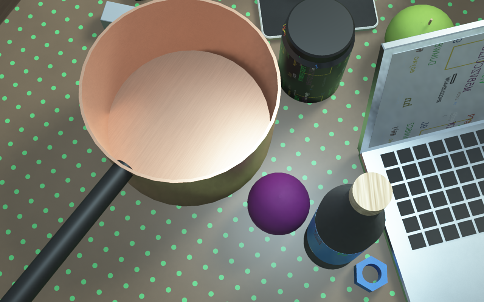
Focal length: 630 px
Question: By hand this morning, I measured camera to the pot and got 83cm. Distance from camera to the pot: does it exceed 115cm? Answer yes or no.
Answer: no

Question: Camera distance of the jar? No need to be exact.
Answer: The camera is 71cm from the jar.

